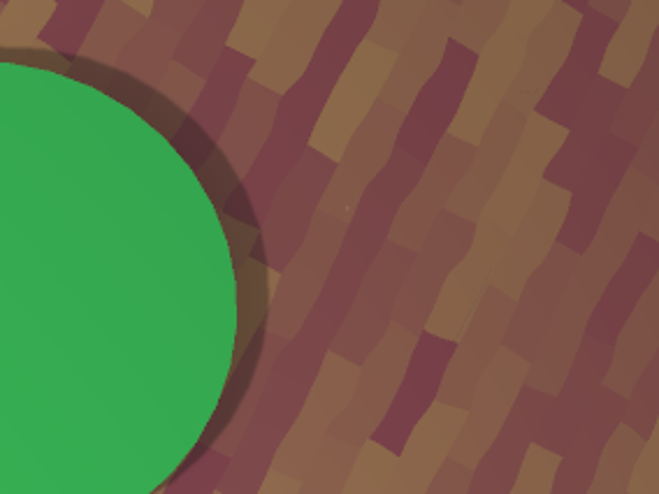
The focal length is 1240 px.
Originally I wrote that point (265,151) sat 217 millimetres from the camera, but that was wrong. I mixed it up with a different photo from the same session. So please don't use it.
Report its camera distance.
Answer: 277 millimetres, roughly.
